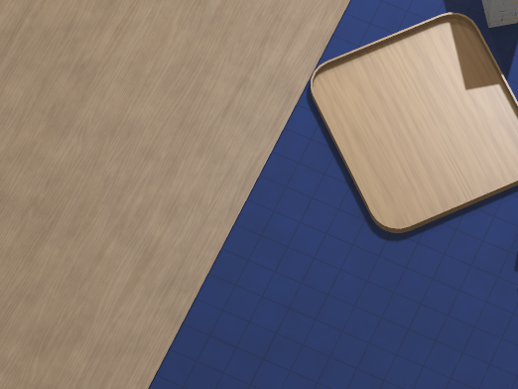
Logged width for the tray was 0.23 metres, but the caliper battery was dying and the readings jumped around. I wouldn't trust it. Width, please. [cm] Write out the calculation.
Depth ≈ 404.1 cm
Edge pixels: (344, 161), (506, 81)
Apparent size = √((506 - 344)² + (161 - 81)²) = 181 px
Focal length ≈ 2510 px
True size = depth · apparent size / focal length = 404.1 · 181 / 2510 = 29.1 cm
